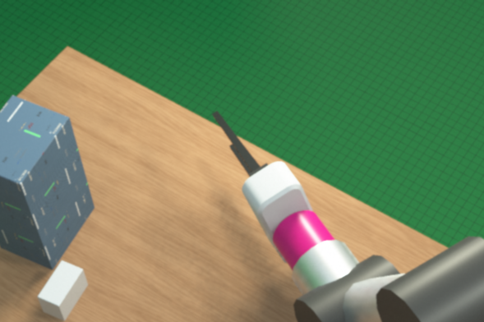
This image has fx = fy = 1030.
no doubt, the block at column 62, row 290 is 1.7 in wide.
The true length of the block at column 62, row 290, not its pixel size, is 2.6 in.
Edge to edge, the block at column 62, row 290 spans 1.7 in.
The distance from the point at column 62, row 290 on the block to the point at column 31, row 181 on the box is 5.9 in.
